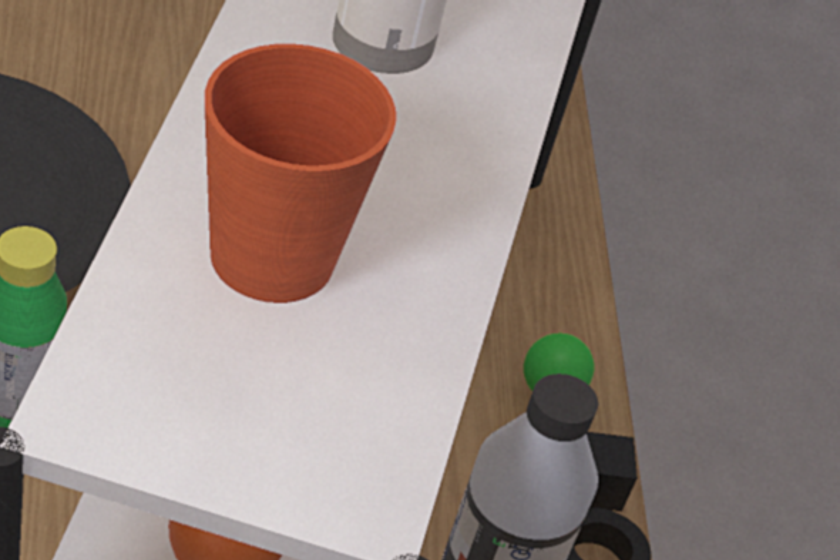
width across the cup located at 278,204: 7.1 cm
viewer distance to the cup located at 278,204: 75.9 cm
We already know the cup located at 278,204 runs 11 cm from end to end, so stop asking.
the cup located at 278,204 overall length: 11 cm
